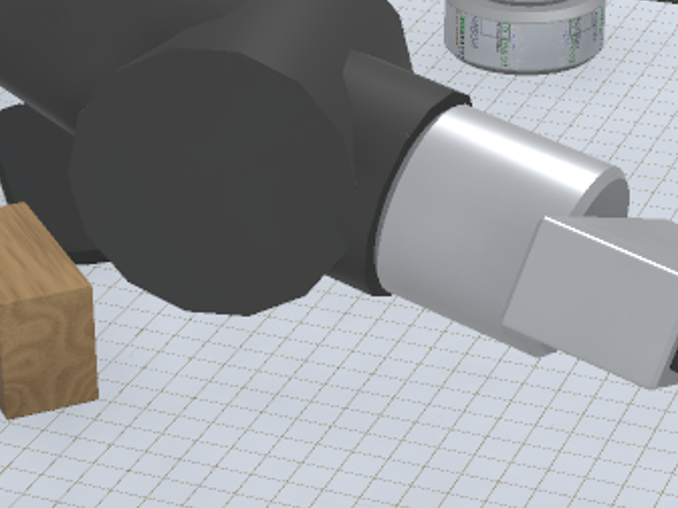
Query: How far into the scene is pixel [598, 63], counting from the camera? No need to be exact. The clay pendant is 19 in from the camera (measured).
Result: 52 in
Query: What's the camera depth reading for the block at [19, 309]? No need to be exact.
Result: 38 in
